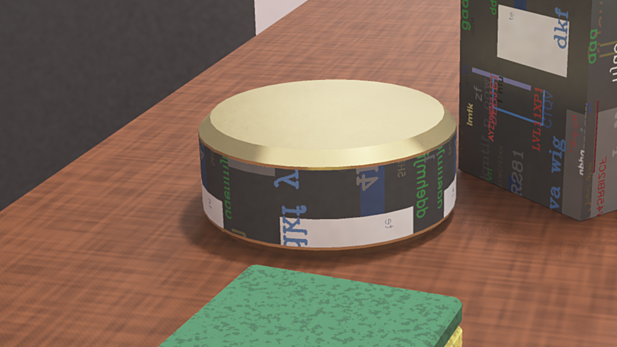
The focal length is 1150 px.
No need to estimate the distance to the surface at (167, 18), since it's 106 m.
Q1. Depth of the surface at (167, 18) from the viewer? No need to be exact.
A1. I think there's been a mix-up: it looks like 106cm, not 106 m.

